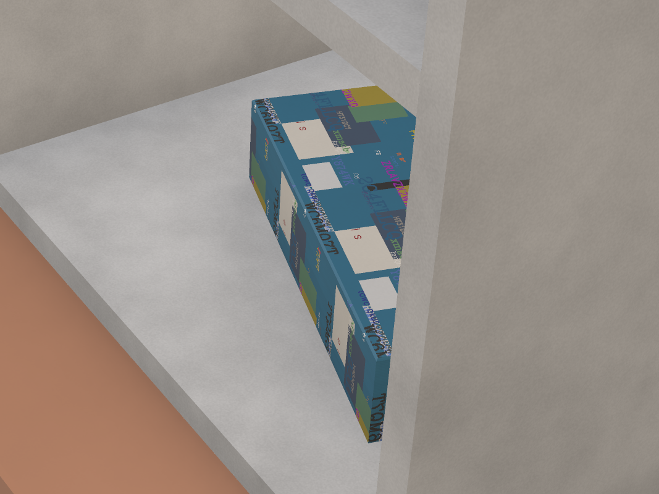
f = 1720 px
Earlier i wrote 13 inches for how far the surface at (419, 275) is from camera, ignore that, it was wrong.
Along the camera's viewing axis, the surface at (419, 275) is 17 inches out.
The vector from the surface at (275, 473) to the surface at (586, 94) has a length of 8 inches.
